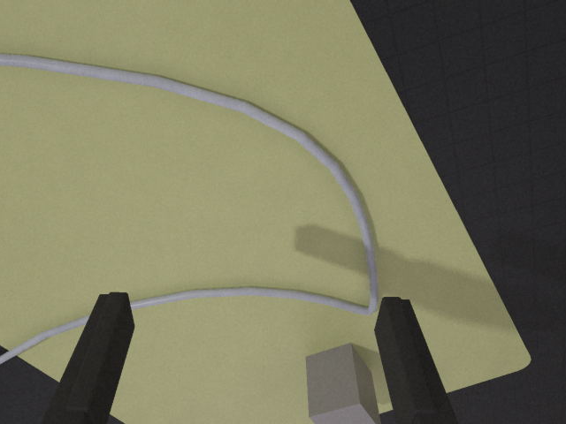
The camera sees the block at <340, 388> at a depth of 26 cm.
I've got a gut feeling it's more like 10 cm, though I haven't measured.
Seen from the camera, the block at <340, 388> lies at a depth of 26 cm.
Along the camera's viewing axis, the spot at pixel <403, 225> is 22 cm out.
